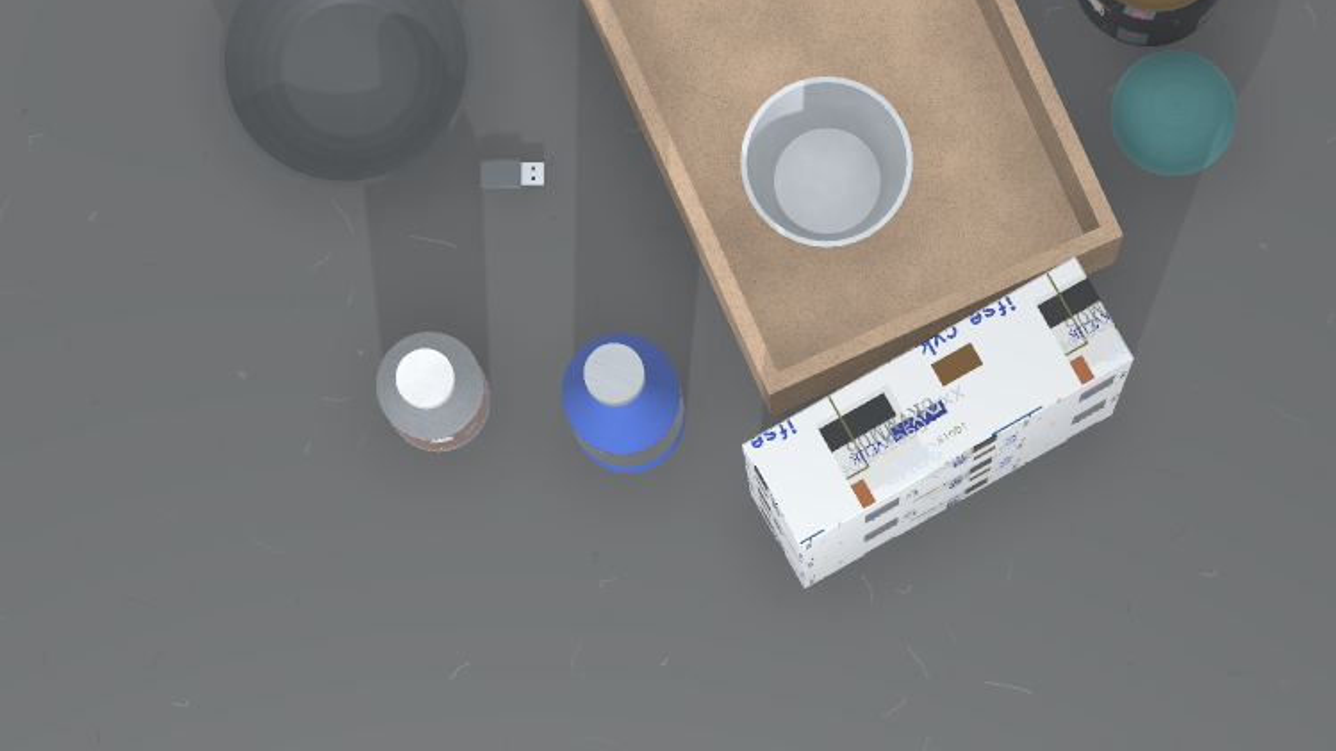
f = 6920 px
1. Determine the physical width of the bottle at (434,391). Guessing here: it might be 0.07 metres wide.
0.05 metres, roughly.
